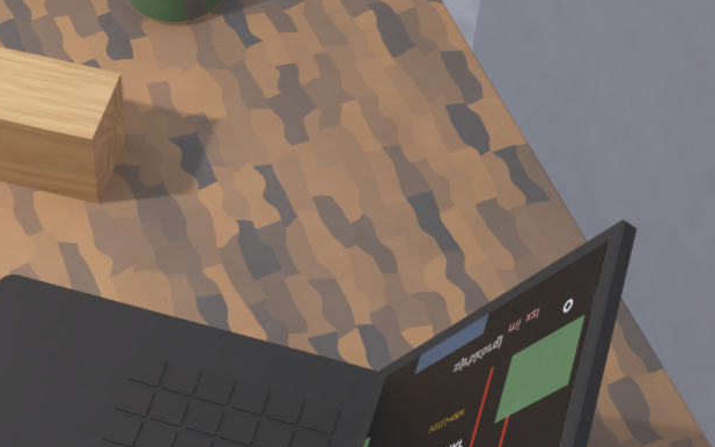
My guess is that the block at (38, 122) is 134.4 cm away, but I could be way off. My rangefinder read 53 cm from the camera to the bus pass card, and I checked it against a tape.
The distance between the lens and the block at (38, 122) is 96.6 cm.
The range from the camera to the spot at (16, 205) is 100.2 cm.
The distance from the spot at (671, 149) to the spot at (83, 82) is 71.2 cm.
